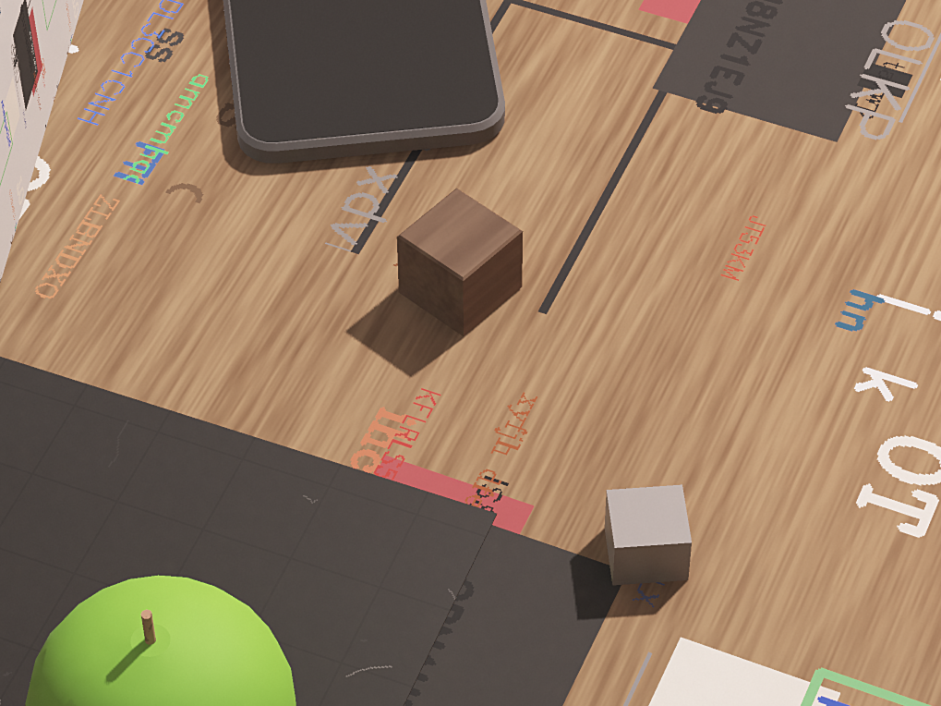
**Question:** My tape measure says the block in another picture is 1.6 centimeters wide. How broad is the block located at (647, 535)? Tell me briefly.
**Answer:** Around 2.1 centimeters, I'd say.

